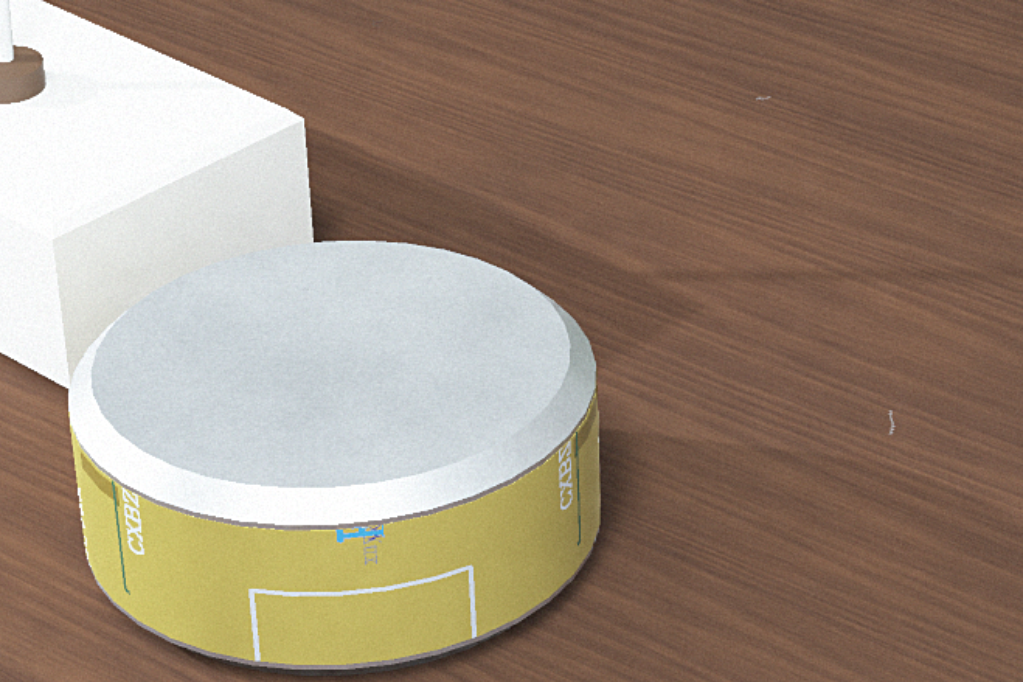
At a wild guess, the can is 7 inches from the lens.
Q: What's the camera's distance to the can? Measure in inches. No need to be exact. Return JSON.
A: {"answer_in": 22}
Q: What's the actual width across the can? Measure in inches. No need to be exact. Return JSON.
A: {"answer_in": 3}
